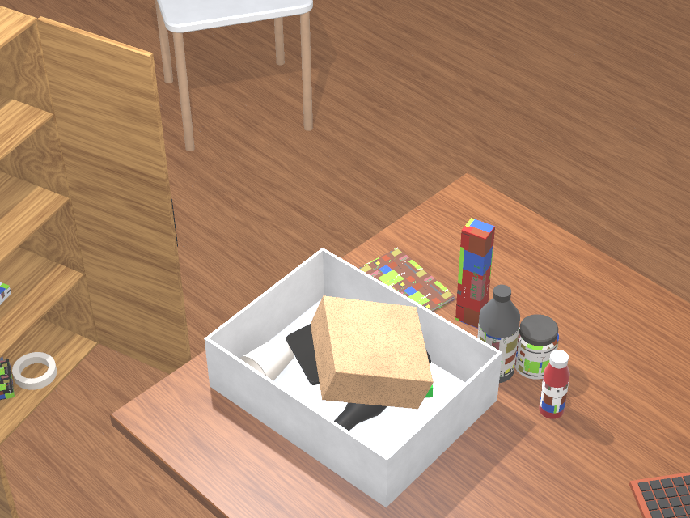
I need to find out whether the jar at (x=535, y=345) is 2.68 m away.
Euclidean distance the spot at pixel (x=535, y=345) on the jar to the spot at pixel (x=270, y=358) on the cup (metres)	0.45
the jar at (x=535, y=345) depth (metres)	2.27
